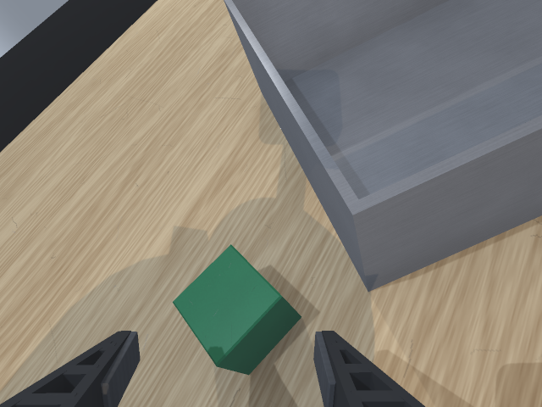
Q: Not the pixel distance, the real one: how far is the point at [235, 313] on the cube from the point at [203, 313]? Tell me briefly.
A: ~1.7 centimeters
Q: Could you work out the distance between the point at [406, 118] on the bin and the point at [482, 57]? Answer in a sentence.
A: It comes to 7.7 centimeters.
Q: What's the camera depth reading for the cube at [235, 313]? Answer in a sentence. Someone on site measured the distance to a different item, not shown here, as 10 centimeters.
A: It's about 15.1 centimeters away.
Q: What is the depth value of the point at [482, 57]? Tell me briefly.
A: Somewhere near 23.8 centimeters.
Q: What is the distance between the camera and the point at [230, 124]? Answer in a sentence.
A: Its depth is about 29.1 centimeters.
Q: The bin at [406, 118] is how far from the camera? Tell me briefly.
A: Estimated at 23 centimeters.
